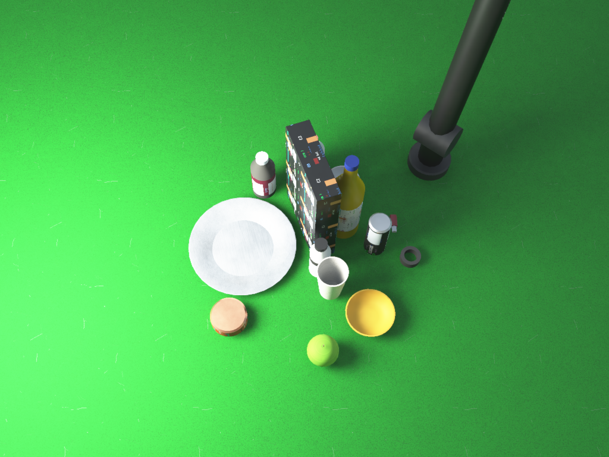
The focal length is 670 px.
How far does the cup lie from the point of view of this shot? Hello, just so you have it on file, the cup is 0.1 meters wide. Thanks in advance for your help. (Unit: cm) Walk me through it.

True size ≈ 10.0 cm (your figure)
Endpoints: (317, 278), (347, 278)
Size in pixels = 347 − 317 = 30 px
Depth = focal length × true size / size in pixels = 670 × 10.0 / 30 = 223.3 cm
